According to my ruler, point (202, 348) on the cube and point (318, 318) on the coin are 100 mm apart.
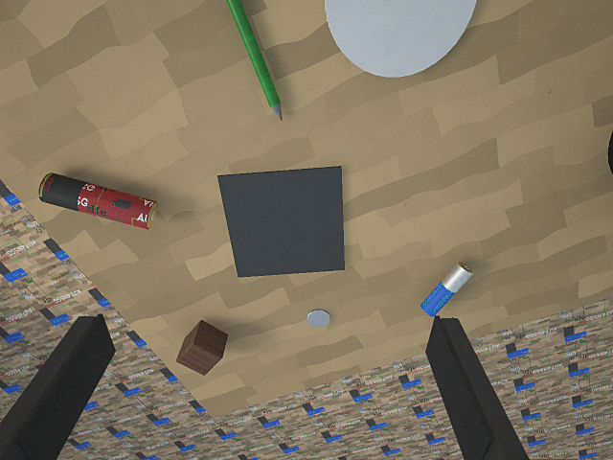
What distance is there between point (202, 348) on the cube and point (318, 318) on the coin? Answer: 100 mm.
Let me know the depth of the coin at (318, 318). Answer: Approximately 321 mm.
